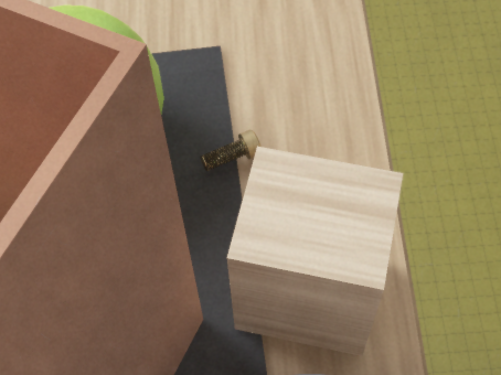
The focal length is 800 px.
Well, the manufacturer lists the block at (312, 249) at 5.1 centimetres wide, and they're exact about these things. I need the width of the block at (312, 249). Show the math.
Physical span = 5.1 cm (from the question)
Answer: 5.1 cm
